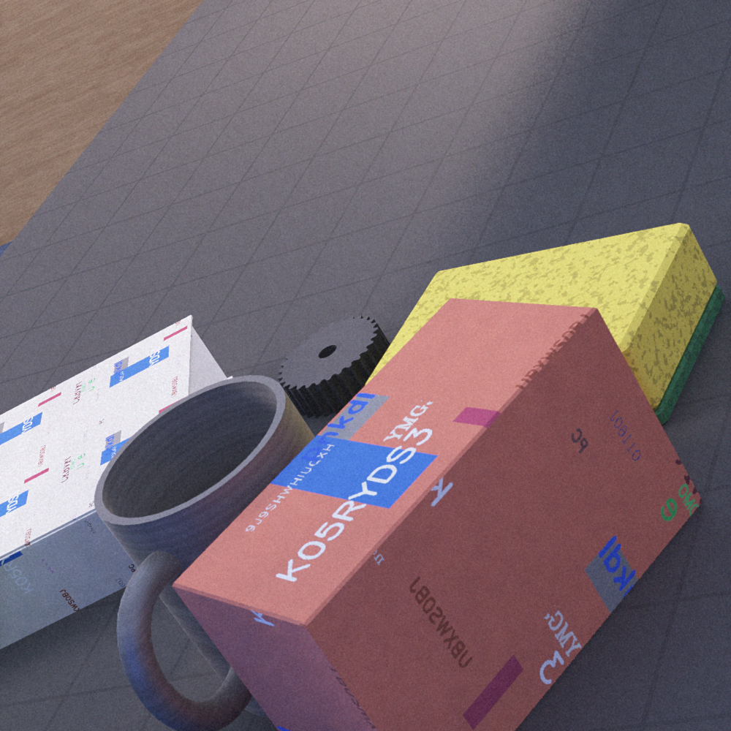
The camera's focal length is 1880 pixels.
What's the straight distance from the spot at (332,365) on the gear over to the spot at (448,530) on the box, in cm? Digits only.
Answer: 23
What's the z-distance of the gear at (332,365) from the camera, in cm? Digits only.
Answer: 72.8
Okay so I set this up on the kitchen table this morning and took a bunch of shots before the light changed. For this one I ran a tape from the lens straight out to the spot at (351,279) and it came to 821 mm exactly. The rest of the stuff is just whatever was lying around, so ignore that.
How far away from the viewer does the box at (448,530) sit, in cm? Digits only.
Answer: 50.5
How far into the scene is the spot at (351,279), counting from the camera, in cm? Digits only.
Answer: 82.1
